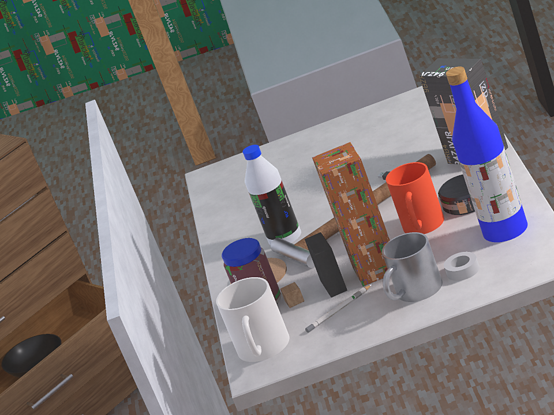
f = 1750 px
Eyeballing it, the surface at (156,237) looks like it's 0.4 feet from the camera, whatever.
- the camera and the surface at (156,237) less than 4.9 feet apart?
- no
